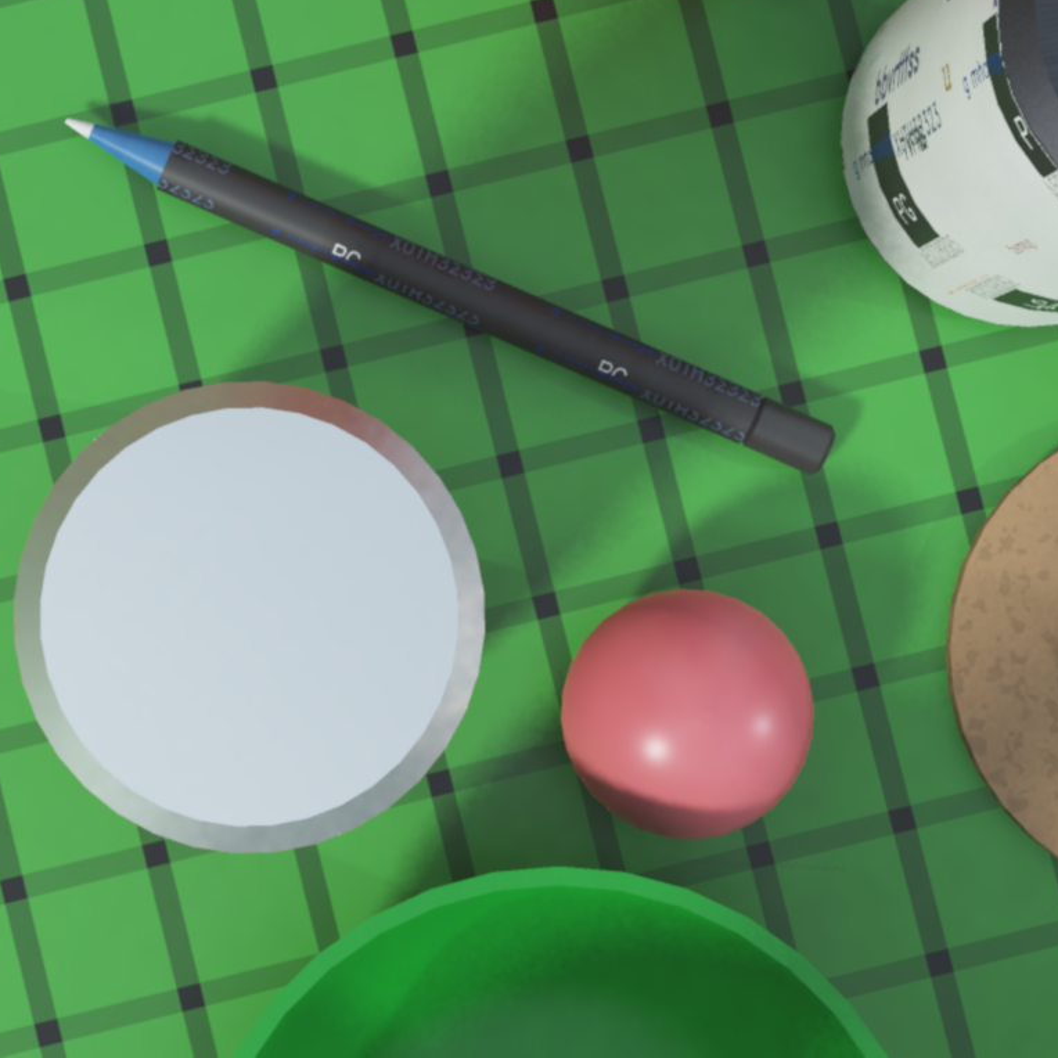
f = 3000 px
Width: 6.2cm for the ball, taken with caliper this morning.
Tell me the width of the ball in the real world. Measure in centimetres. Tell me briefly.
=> 6.2 cm, going by the figure you gave.
